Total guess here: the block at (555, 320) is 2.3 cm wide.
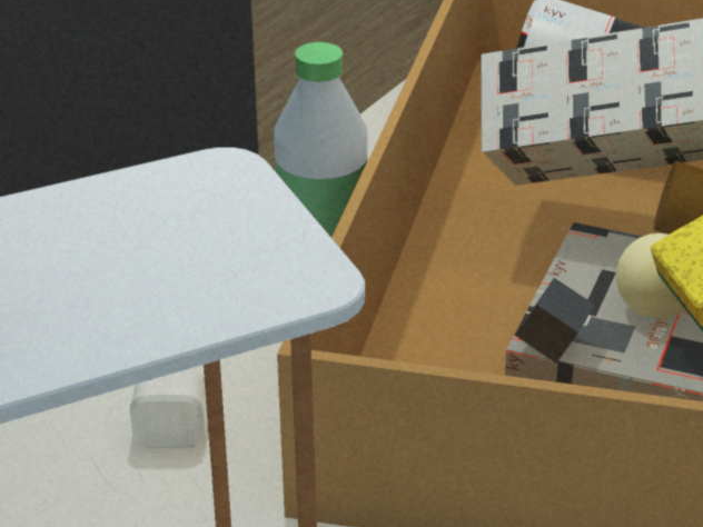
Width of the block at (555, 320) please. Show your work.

Depth ≈ 104.4 cm
Edges: (534, 306), (576, 334)
Apparent span = sqrt((576 - 534)^2 + (334 - 306)^2) = 50 px
Focal length ≈ 1660 px
True span = depth * apparent span / focal length = 104.4 * 50 / 1660 = 3.1 cm
